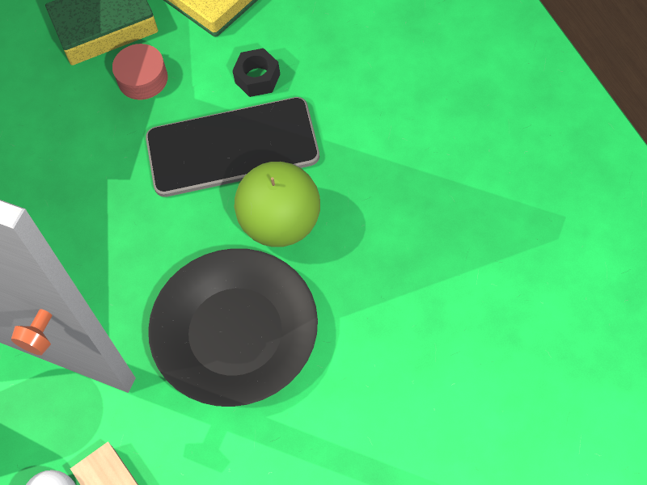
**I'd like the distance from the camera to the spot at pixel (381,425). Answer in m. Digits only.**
0.85

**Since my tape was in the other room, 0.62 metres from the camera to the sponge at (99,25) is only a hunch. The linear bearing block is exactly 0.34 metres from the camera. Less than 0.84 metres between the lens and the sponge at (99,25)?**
no

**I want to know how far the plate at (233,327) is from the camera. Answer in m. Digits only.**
0.89

